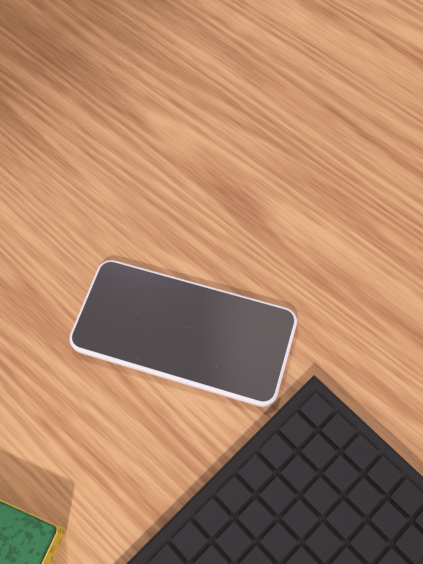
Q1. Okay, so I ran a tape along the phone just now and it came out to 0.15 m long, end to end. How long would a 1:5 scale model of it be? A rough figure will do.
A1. 0.03 m

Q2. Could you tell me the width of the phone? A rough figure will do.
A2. about 0.07 m

